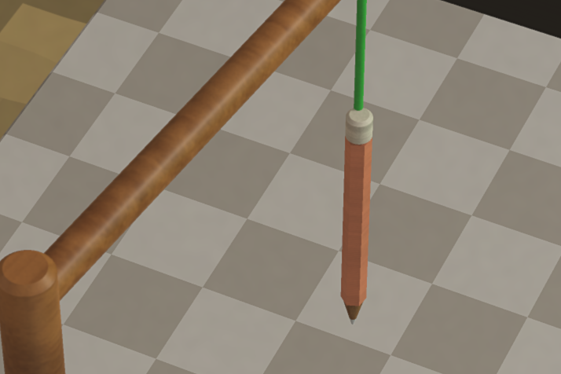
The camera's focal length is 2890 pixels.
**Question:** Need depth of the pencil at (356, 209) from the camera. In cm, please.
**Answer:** Approx. 84.1 centimeters.

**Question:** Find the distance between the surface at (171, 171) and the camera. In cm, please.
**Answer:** Approx. 71.9 centimeters.

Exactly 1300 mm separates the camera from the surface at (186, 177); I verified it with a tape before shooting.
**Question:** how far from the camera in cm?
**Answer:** 130 centimeters.

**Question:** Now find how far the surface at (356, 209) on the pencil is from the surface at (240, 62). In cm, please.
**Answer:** Approx. 11.7 centimeters.

